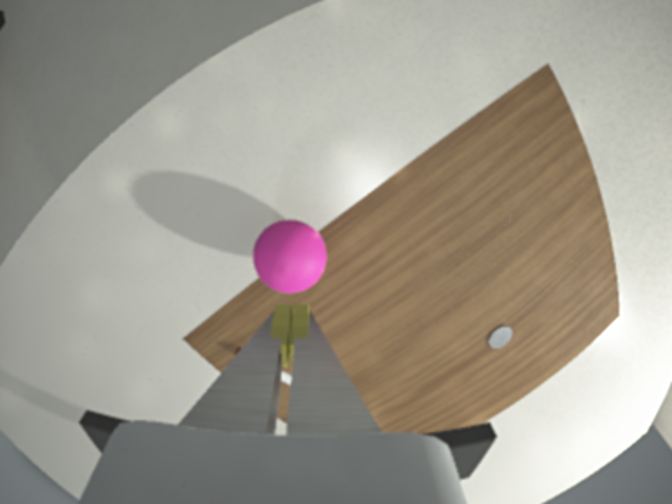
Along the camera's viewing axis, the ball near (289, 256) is 17.4cm out.
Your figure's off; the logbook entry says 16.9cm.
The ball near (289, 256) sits 16.9cm from the camera.
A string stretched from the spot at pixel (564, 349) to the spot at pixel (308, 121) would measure 34.1cm.
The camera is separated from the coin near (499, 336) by 25cm.
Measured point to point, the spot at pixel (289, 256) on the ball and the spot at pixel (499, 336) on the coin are 20.8cm apart.
